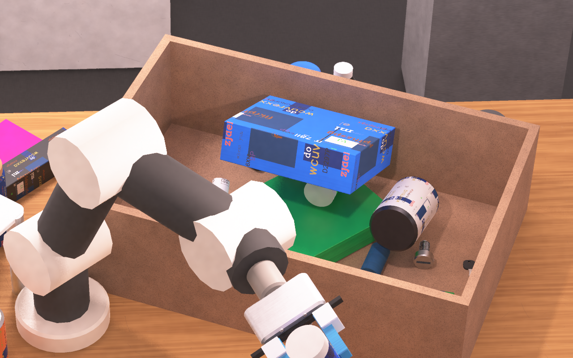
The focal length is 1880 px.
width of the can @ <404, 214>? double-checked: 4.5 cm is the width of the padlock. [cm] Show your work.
Depth: about 272.0 cm
Edges: (383, 199), (424, 227)
Apparent size = sqrt((424 - 383)^2 + (227 - 199)^2) = 50 px
True size = depth * apparent size / focal length = 272.0 * 50 / 1880 = 7.2 cm
